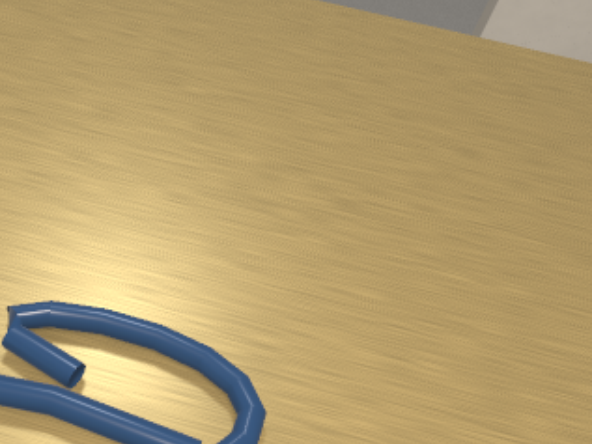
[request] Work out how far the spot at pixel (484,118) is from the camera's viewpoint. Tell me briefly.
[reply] The camera is 27.1 cm from the spot at pixel (484,118).
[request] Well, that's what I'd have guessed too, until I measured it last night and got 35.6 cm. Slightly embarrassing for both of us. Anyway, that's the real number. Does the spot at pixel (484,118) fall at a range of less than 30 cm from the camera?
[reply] nope
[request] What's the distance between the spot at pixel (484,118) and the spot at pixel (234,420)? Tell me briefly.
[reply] Straight line: 24 cm.
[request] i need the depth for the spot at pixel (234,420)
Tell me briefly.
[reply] 18.1 cm.
